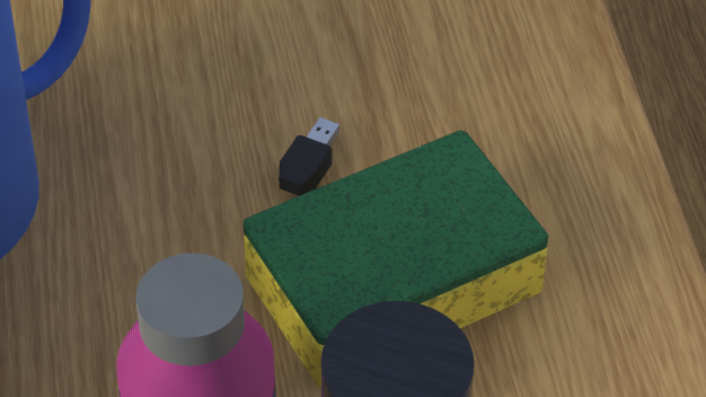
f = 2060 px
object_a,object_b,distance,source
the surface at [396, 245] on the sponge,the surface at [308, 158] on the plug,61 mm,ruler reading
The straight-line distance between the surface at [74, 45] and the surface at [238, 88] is 62 mm.
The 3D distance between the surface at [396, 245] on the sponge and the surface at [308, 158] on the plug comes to 61 mm.
